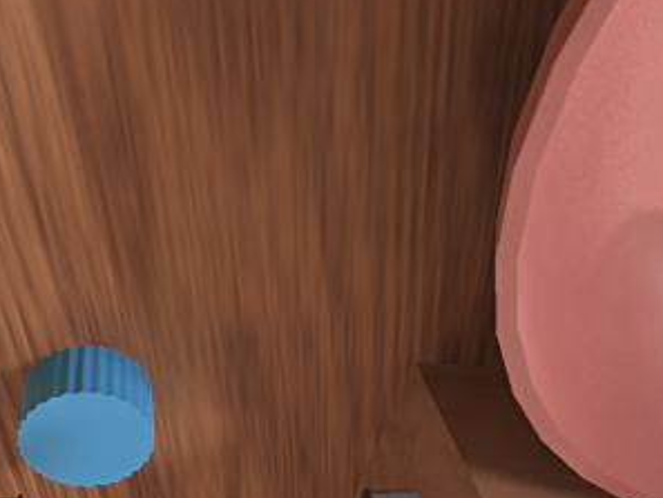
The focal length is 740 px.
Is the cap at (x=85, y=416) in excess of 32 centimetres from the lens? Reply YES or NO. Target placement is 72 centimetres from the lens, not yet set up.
NO.

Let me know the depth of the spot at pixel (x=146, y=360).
16 centimetres.

